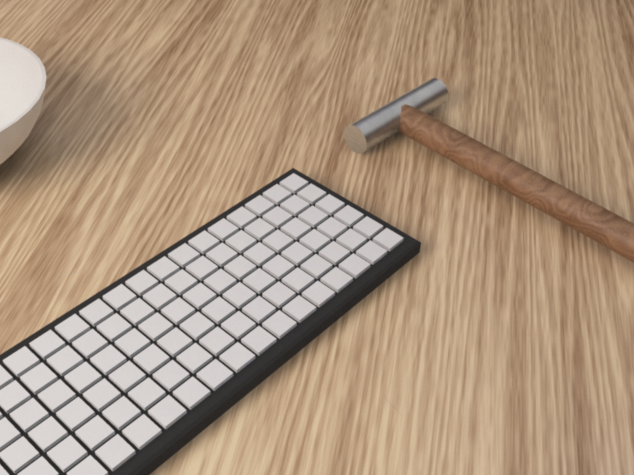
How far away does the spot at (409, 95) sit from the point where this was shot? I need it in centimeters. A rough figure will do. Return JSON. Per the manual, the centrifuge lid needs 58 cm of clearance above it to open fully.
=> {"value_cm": 72}
